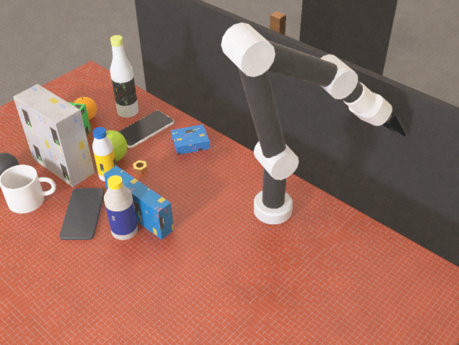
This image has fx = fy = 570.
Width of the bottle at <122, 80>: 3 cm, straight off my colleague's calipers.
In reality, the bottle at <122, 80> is 3 cm wide.
